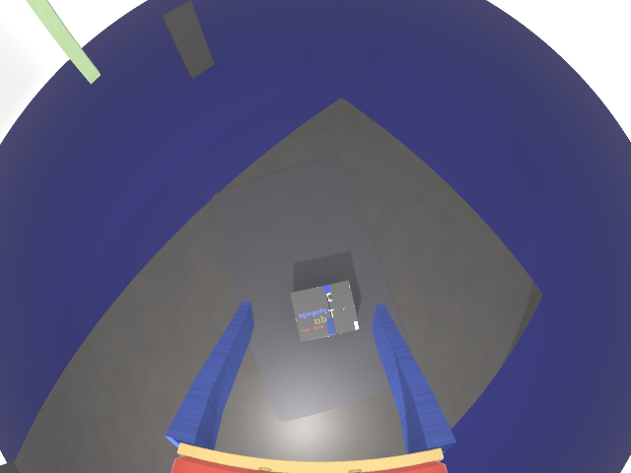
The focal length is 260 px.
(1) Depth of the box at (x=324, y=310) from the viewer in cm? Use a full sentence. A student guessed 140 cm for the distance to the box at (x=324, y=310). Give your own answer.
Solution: Measured from the camera, the box at (x=324, y=310) is 35.9cm away.
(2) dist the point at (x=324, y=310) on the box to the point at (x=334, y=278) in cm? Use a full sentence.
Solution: The Euclidean distance from the point at (x=324, y=310) on the box to the point at (x=334, y=278) measures 7.5cm.
